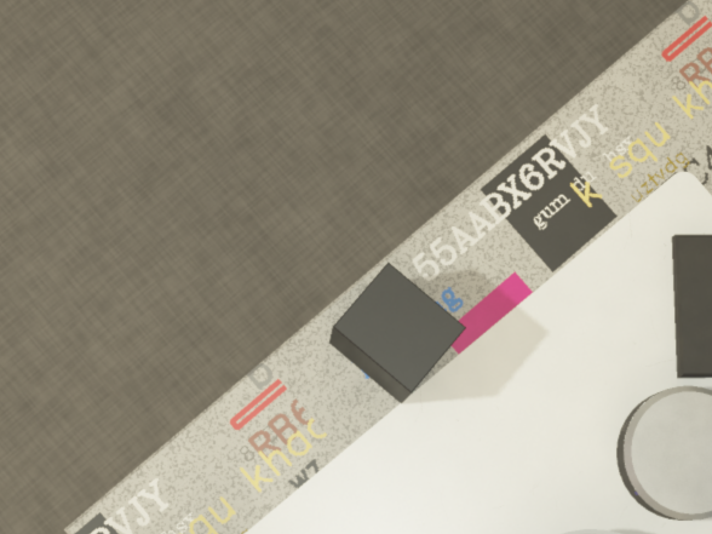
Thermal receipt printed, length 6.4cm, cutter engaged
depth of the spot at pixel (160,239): 182.9cm.
